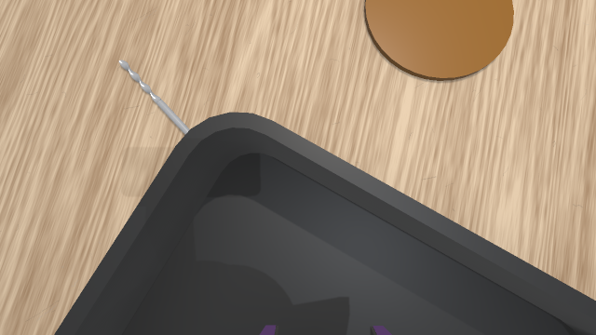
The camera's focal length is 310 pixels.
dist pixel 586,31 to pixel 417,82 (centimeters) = 12
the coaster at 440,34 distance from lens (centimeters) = 19
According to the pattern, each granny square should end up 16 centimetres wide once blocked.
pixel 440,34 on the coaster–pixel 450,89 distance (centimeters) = 4
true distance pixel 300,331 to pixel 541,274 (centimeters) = 12
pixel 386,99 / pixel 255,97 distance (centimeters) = 8
